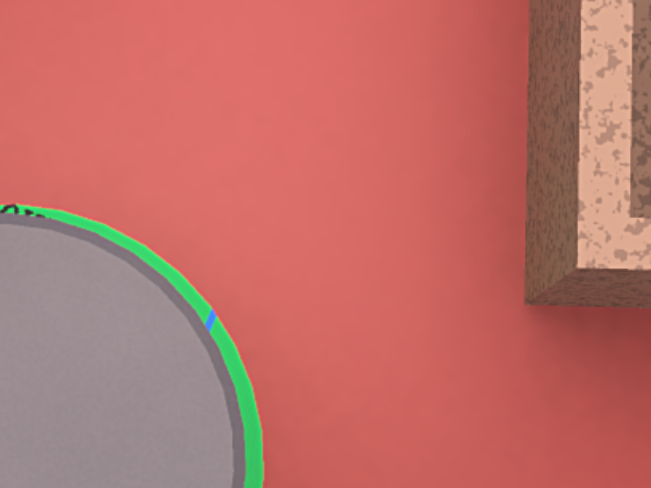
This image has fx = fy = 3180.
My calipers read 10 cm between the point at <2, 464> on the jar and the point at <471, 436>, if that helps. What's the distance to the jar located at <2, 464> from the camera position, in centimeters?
39.5 cm
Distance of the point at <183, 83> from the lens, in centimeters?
47.7 cm
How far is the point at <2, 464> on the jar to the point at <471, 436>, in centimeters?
10 cm
